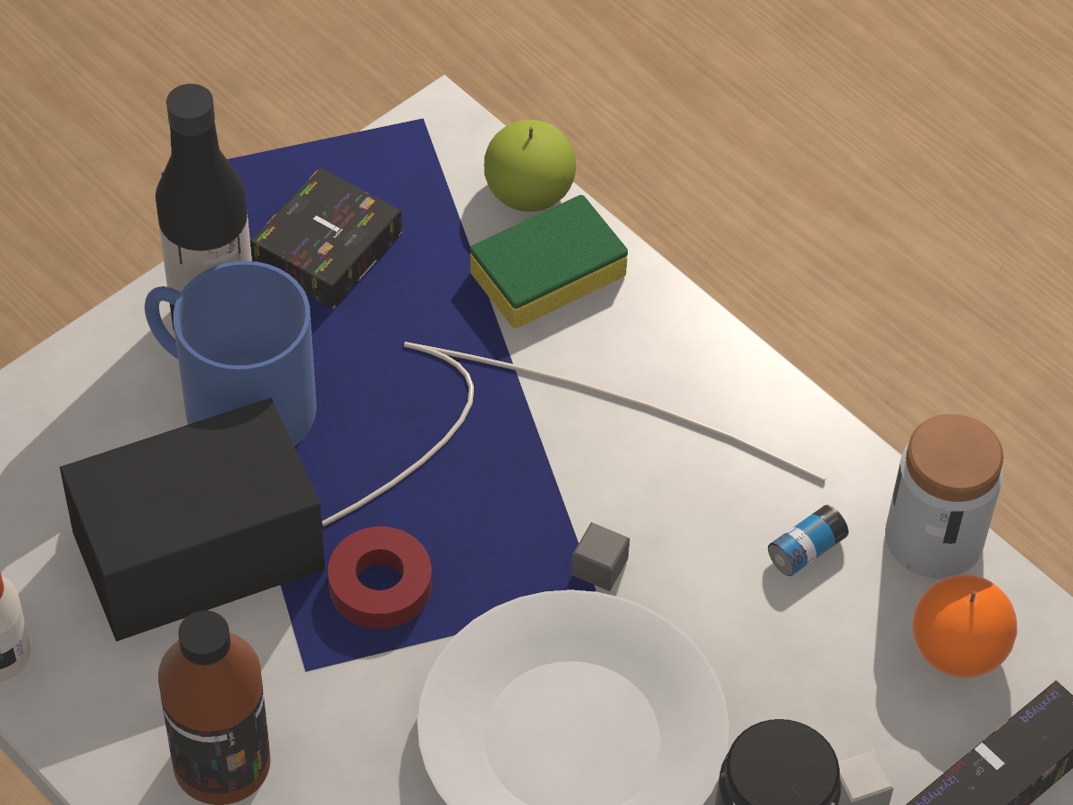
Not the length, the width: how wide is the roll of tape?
0.07 meters
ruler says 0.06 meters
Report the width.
0.06 meters
